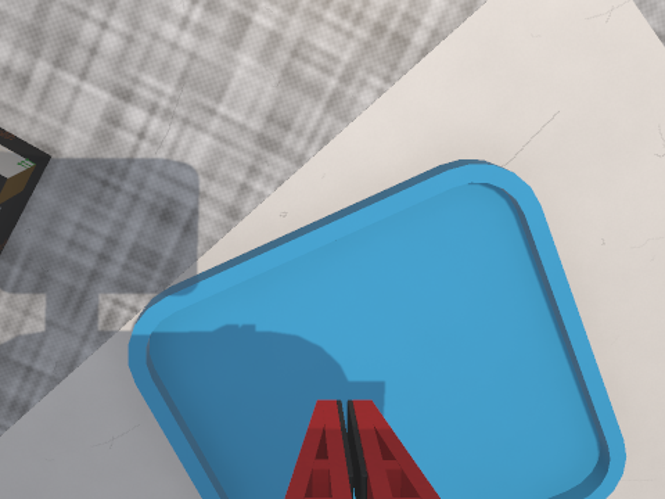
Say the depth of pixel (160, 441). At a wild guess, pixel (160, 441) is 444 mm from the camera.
Around 269 mm.
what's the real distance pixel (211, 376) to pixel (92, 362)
Around 46 mm.
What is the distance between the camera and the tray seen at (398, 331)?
Around 263 mm.
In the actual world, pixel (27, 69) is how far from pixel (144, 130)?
Around 44 mm.
